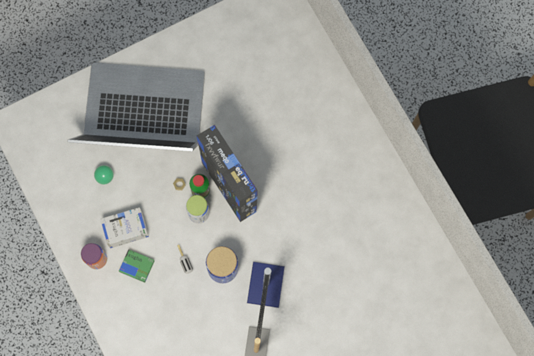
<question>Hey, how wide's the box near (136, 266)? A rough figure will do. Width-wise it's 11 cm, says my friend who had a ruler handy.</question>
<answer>11 cm</answer>
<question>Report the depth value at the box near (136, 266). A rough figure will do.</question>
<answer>around 358 cm</answer>
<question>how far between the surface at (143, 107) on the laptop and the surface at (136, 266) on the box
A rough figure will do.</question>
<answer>around 64 cm</answer>
